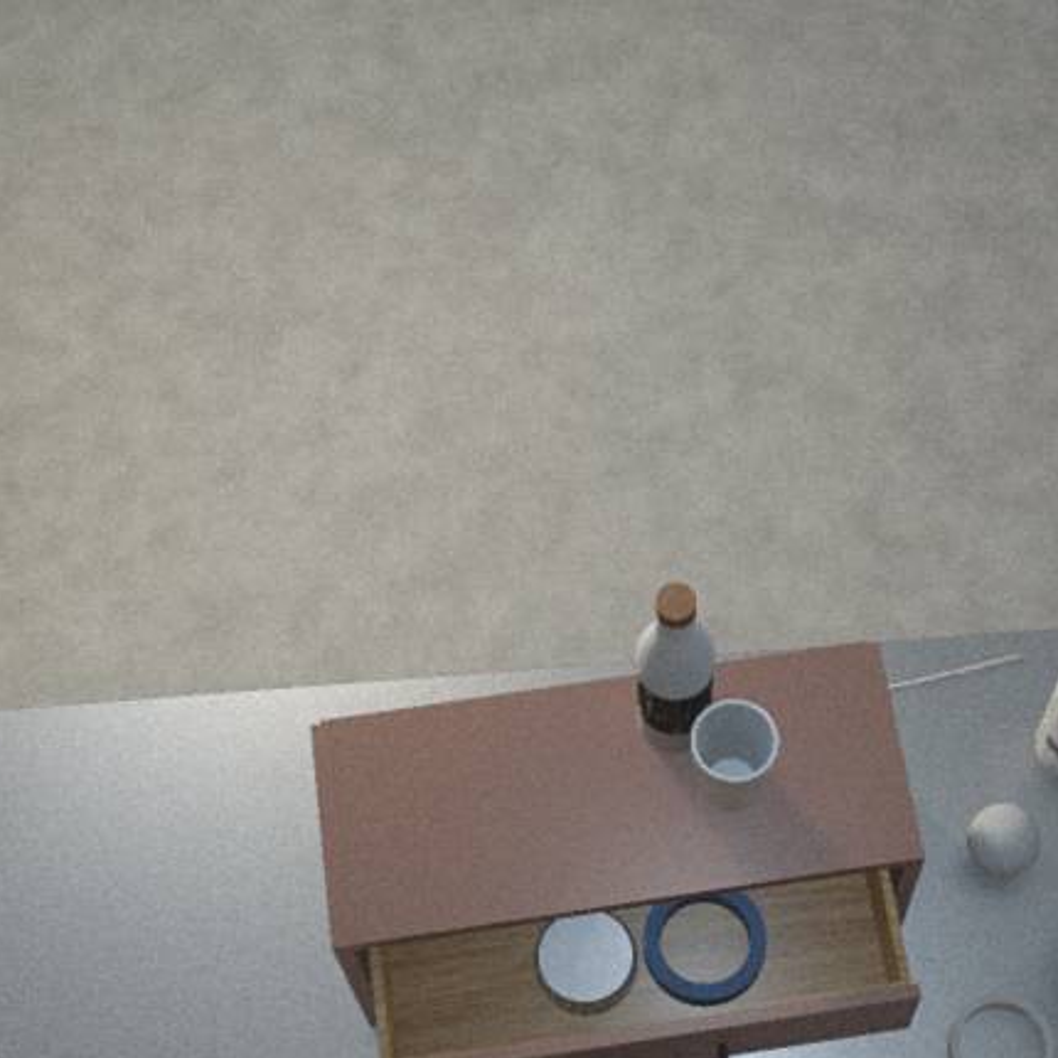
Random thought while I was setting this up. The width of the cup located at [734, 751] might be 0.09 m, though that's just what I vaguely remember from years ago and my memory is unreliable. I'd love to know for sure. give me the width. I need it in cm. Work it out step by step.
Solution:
Depth ≈ 174.2 cm
Opposite edges: (695, 755), (773, 755)
Size in pixels = 773 - 695 = 78 px
Focal length ≈ 2190 px
True size = depth * size in pixels / focal length = 174.2 * 78 / 2190 = 6.2 cm
